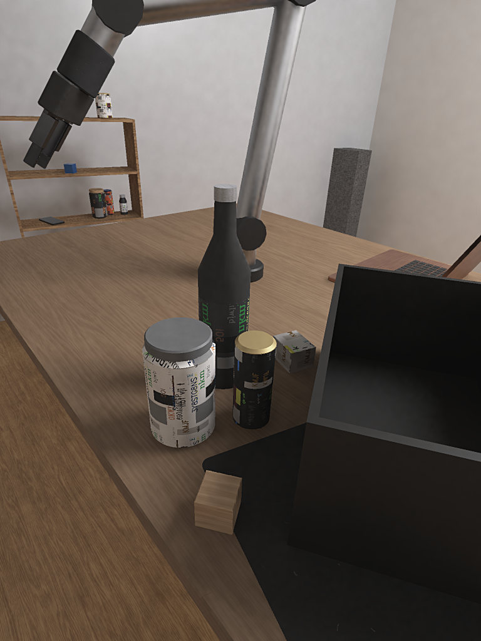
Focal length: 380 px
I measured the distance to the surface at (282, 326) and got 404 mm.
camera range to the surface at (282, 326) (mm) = 404
